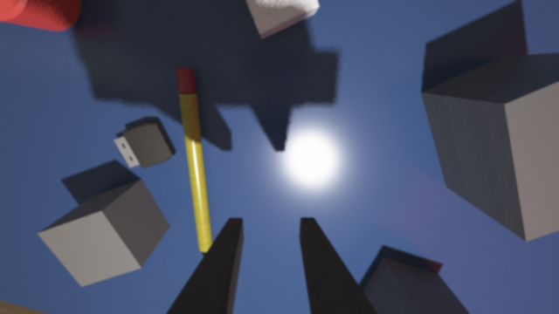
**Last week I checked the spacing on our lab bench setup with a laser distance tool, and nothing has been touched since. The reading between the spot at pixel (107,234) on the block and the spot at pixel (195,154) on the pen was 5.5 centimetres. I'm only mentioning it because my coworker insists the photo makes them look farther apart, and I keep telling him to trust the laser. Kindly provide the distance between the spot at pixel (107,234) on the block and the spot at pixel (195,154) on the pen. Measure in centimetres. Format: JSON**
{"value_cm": 5.5}

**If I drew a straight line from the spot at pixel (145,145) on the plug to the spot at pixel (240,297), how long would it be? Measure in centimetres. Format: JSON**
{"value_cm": 12.7}

